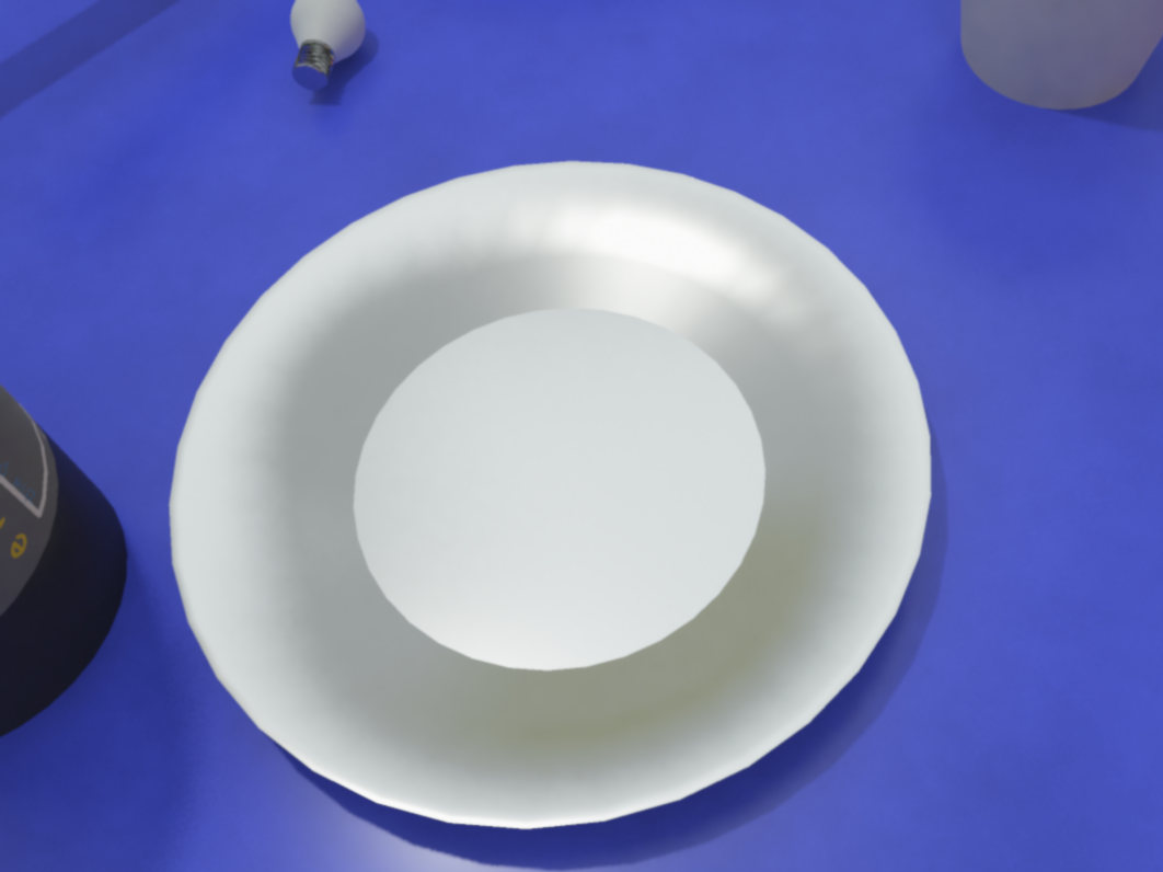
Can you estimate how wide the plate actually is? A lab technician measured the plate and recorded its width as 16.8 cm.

16.8 cm.

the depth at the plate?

28.4 cm.

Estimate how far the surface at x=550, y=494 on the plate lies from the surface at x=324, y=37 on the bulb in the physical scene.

16 cm.

